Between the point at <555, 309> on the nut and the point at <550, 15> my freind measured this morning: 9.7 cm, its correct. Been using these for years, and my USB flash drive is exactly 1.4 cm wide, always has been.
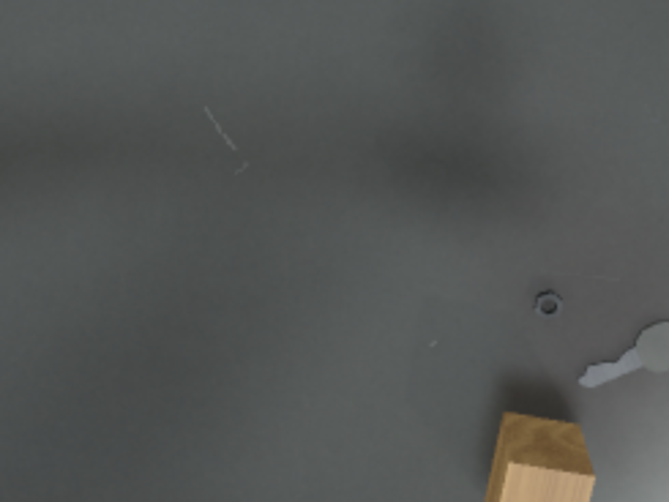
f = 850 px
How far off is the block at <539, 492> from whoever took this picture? About 26.2 cm
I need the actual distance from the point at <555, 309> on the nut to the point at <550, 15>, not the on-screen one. 9.7 cm
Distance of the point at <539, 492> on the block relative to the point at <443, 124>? About 12.3 cm
